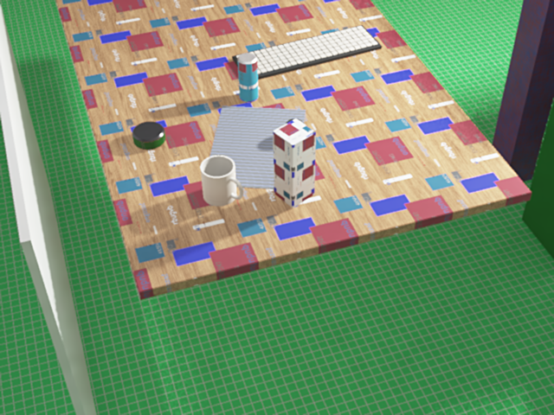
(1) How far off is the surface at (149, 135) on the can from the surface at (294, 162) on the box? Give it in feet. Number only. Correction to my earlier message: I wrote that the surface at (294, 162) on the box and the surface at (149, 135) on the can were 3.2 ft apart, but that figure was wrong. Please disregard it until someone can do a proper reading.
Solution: 1.5
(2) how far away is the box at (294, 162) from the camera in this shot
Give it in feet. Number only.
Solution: 6.2
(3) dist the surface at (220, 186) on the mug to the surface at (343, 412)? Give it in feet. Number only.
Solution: 3.5
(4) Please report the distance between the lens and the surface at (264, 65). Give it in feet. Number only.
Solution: 7.9
